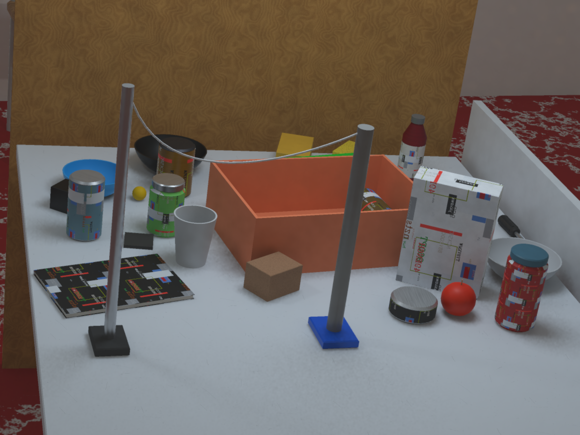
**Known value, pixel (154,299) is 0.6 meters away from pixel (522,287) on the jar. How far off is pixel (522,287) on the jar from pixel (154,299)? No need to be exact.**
0.6 meters

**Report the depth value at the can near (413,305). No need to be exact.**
Roughly 2.1 meters

